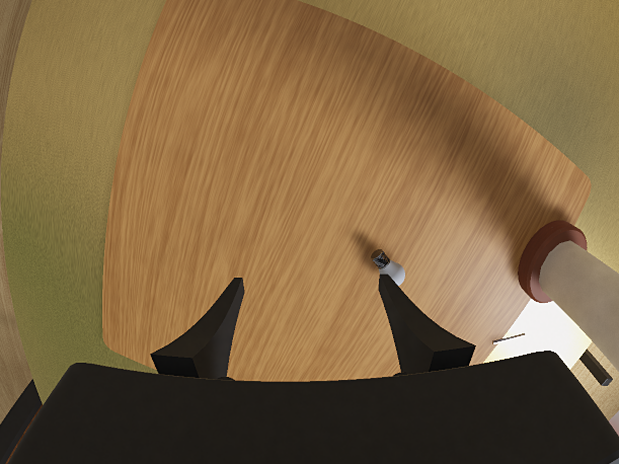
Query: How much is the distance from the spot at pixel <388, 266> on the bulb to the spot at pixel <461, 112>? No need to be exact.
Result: roughly 5 in
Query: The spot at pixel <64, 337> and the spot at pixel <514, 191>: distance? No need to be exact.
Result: roughly 21 in
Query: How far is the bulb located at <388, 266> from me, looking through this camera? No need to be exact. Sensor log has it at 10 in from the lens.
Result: 10 in
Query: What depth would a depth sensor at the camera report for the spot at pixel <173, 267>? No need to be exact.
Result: roughly 11 in
